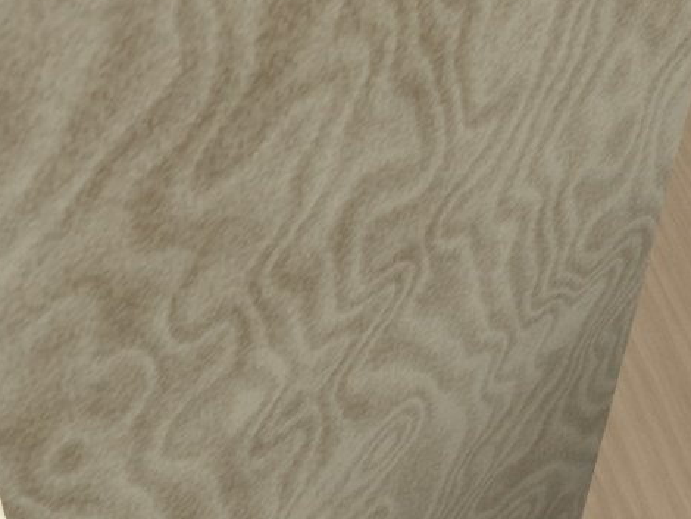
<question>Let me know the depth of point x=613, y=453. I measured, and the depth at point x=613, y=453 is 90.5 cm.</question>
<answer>90.5 cm</answer>
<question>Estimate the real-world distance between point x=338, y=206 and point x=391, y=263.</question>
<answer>3.3 cm</answer>
